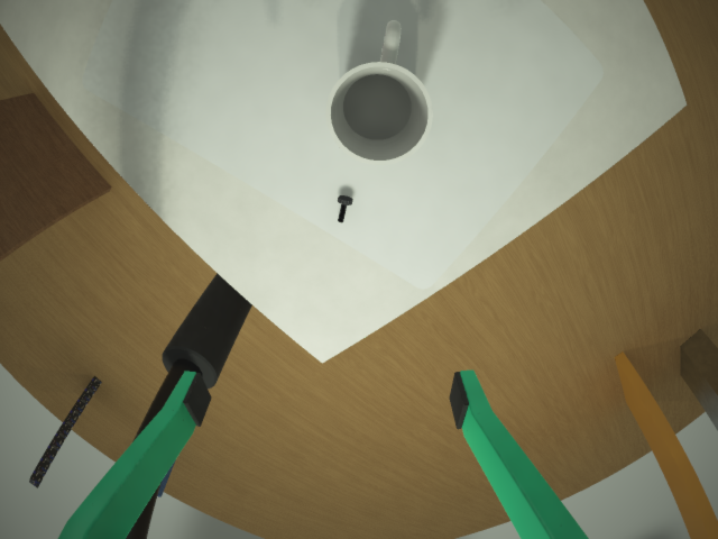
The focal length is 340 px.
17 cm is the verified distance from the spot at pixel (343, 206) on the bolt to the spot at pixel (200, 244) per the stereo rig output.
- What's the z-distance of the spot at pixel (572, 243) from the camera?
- about 133.2 cm
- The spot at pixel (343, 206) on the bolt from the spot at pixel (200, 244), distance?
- 17 cm
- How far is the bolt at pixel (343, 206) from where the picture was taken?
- about 31.6 cm
